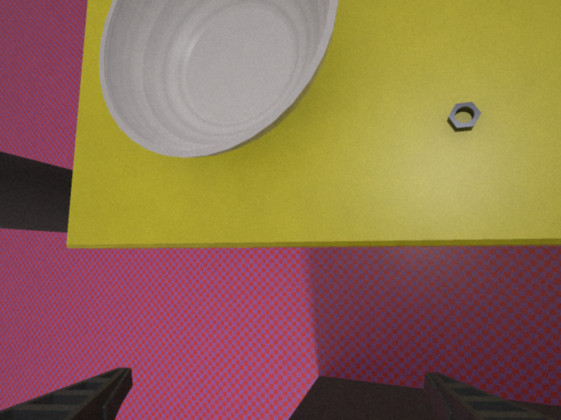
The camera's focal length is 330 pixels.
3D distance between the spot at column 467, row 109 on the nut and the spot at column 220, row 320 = 0.858m
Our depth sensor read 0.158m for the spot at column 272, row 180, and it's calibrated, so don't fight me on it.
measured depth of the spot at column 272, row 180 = 0.158m
